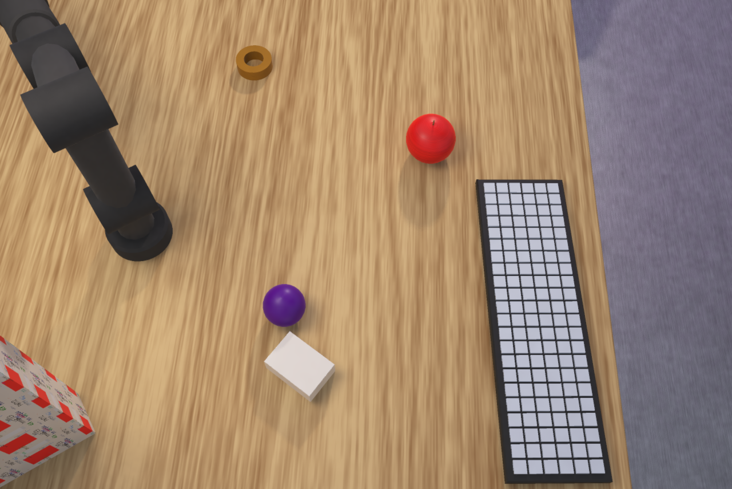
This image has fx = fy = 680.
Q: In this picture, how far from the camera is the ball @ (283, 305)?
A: 0.88 meters
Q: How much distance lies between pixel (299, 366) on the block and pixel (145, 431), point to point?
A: 0.21 meters
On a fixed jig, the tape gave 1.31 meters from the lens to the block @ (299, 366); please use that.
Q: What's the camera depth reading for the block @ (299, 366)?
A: 1.31 meters
